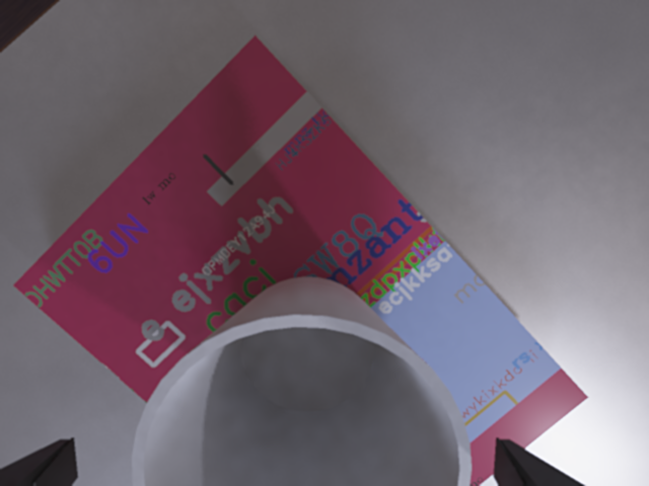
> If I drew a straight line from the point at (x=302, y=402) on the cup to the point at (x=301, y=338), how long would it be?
around 28 mm
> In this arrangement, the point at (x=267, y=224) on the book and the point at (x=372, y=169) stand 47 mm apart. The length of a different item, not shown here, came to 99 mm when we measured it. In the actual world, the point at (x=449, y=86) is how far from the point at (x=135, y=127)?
around 141 mm
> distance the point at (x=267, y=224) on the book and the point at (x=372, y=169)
47 mm
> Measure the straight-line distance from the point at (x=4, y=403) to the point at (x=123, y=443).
around 61 mm
